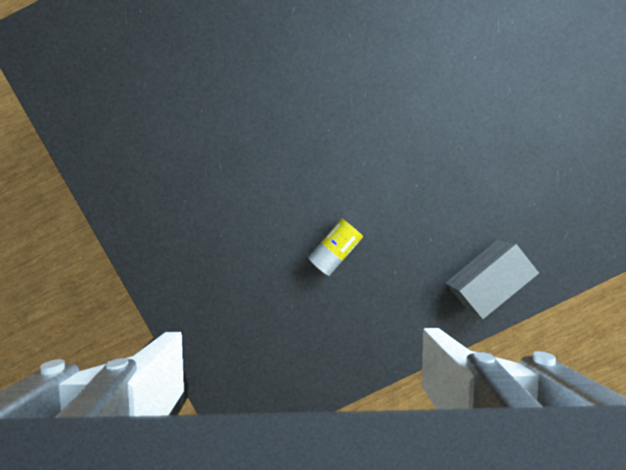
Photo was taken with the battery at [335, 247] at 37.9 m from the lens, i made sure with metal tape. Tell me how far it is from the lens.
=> Roughly 37.9 centimetres. The 37.9 m figure must have the wrong number or unit.
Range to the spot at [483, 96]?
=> 39.9 centimetres
